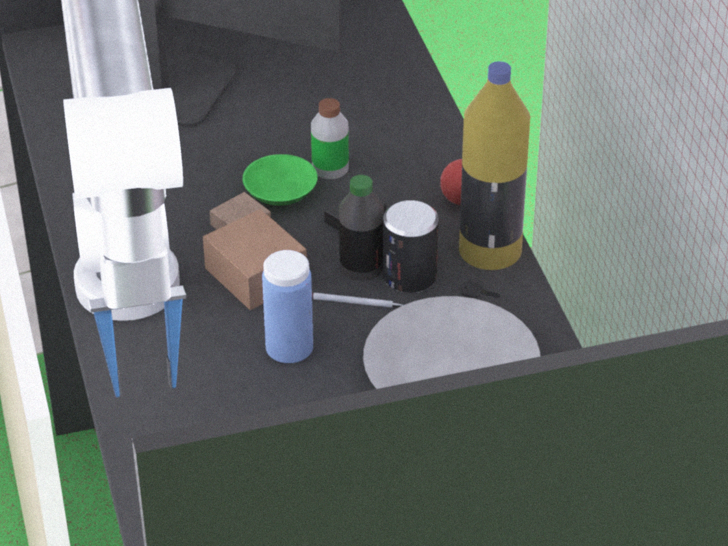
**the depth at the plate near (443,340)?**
2.63 meters

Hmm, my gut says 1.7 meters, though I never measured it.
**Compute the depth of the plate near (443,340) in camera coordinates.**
2.63 meters

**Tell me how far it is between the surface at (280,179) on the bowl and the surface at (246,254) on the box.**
0.24 meters

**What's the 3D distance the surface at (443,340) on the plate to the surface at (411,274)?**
0.11 meters

